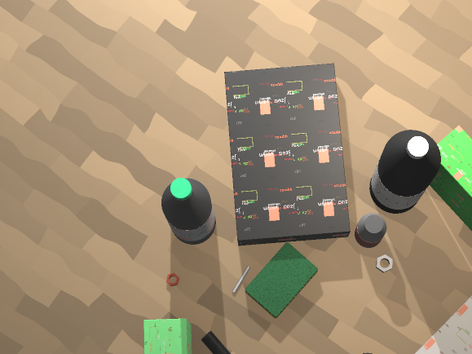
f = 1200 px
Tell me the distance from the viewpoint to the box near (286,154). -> approx. 1.98 metres
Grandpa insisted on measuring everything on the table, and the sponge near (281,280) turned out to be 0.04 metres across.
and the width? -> 0.04 metres
